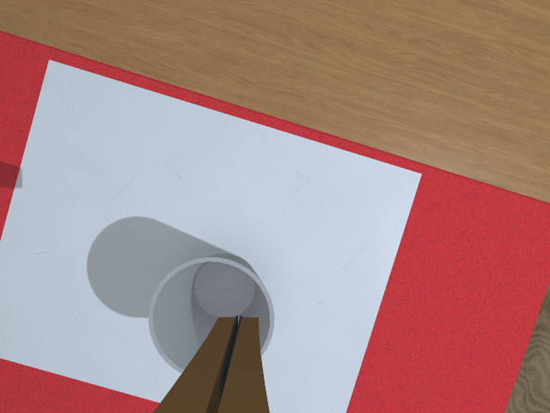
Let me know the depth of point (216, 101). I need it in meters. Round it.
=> 0.35 m
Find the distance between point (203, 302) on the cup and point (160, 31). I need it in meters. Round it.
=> 0.8 m
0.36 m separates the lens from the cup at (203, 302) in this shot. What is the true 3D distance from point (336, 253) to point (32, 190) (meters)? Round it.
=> 0.27 m
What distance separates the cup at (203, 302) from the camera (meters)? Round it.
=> 0.36 m
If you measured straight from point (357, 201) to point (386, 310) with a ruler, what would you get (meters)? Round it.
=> 0.1 m
